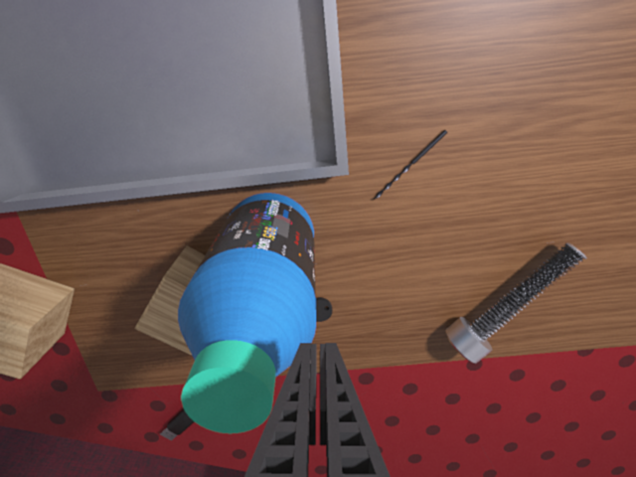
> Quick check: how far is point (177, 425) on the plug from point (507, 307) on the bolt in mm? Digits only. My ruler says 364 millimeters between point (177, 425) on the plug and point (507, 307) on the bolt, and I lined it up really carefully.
364
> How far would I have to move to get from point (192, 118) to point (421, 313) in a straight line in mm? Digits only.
273
